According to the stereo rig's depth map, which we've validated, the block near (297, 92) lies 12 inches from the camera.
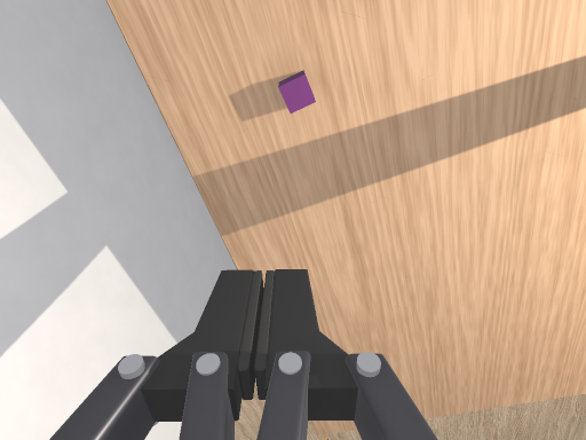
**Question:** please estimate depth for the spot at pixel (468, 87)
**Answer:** 13 inches

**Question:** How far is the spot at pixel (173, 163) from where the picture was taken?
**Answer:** 35 inches

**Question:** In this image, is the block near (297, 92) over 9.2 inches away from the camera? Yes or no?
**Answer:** Yes

